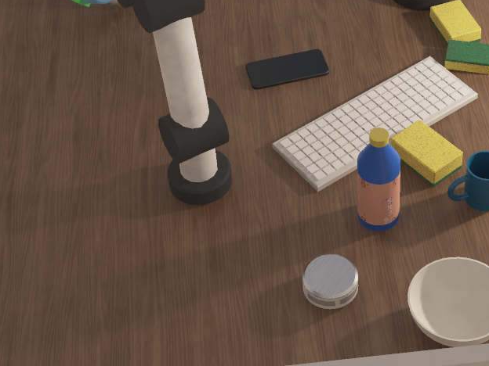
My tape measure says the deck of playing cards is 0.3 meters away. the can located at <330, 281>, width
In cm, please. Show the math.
Distance ≈ 182.9 cm
Endpoints: (302, 281), (357, 281)
Apparent size = 357 - 302 = 55 px
Focal length ≈ 1210 px
True size = distance · apparent size / focal length = 182.9 · 55 / 1210 = 8.3 cm
